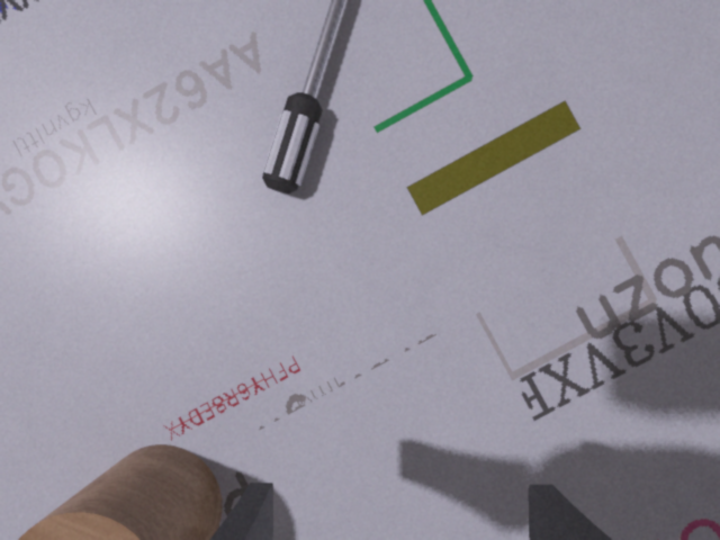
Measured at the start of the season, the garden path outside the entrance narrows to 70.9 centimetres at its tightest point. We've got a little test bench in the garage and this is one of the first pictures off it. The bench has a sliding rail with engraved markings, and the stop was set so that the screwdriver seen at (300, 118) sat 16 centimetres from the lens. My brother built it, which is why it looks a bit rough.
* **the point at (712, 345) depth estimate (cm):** 17
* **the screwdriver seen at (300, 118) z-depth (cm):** 16
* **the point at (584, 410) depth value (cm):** 17.1
